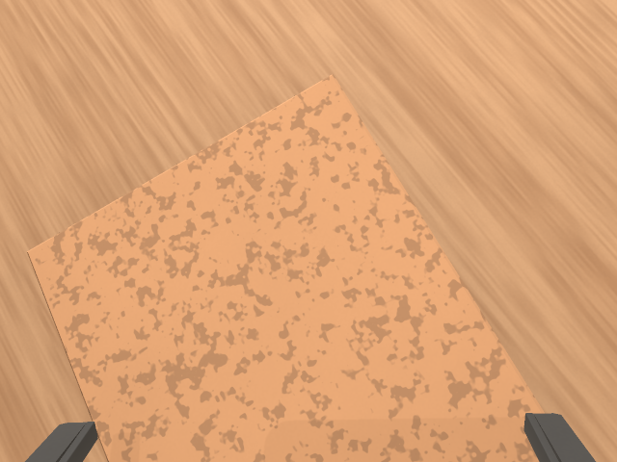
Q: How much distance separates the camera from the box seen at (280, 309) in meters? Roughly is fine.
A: Approximately 0.15 metres
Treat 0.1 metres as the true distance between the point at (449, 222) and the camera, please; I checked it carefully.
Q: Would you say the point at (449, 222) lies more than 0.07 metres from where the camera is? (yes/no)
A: Yes
